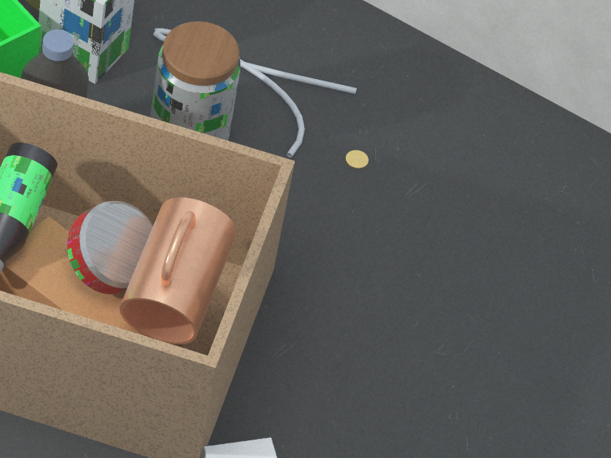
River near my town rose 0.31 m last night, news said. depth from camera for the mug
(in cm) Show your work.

True span: about 13.6 cm
Edge pixels: (151, 337), (205, 202)
Apparent span = sqrt((205 - 151)^2 + (337 - 202)^2) = 145 px
Focal length: about 2850 px
Distance = focal length * true span / apparent span = 2850 * 13.6 / 145 = 267.3 cm
